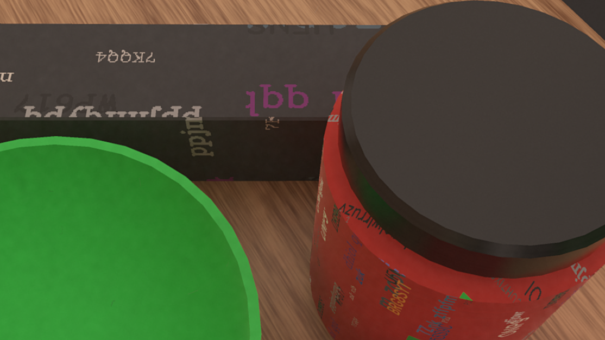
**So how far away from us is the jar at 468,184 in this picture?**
roughly 149 mm

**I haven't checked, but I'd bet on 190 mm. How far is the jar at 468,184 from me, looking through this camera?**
roughly 149 mm

